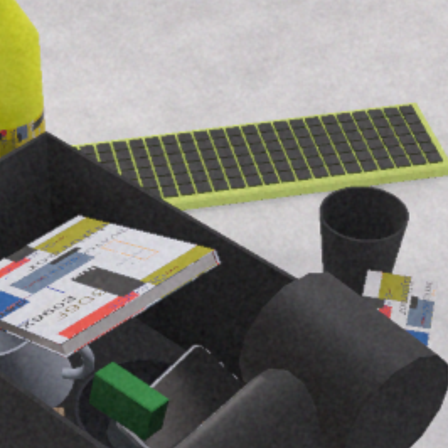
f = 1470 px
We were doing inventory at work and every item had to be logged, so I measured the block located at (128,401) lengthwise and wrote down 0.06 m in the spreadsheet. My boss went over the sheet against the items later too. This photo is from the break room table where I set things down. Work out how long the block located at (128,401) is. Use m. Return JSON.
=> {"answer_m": 0.06}
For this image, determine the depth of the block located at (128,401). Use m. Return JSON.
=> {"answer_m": 1.05}
